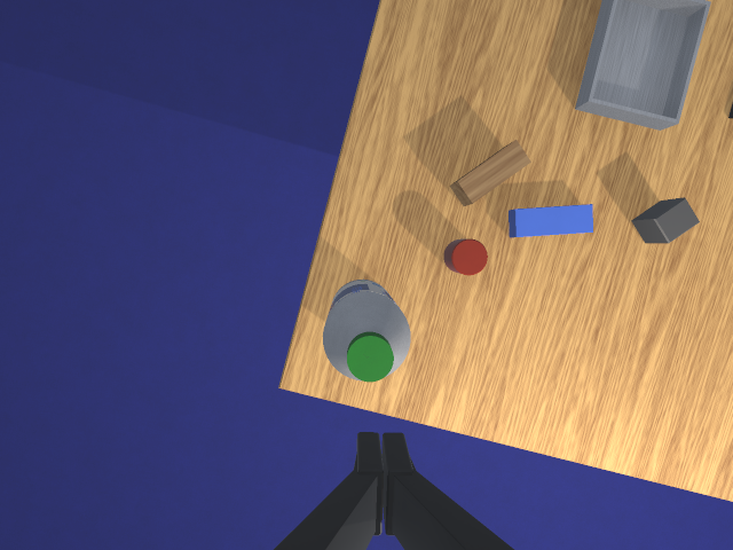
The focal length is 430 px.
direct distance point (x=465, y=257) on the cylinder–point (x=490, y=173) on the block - 0.088 metres.
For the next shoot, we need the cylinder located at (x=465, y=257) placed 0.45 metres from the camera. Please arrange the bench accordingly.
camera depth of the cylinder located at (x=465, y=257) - 0.436 metres.
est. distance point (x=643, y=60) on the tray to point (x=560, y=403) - 0.386 metres.
